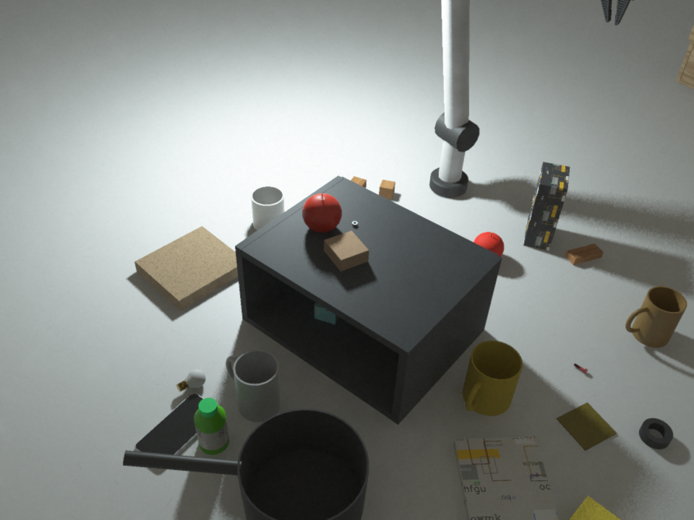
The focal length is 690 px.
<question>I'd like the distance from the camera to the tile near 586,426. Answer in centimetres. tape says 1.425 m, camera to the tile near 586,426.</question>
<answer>142.5</answer>
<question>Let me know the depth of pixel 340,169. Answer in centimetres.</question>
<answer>208.2</answer>
